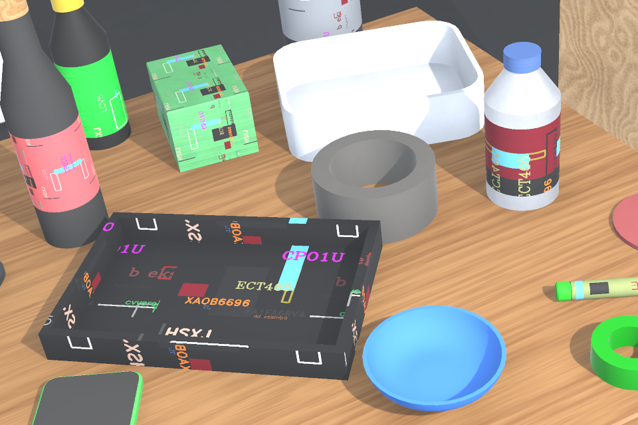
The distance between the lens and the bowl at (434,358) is 29.6 inches.
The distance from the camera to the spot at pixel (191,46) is 105.8 inches.
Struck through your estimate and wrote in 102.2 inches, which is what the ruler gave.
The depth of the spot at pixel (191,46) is 102.2 inches.
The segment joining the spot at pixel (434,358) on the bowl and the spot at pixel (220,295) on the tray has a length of 7.2 inches.
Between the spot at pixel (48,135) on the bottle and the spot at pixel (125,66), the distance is 69.4 inches.
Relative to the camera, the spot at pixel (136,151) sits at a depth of 39.7 inches.
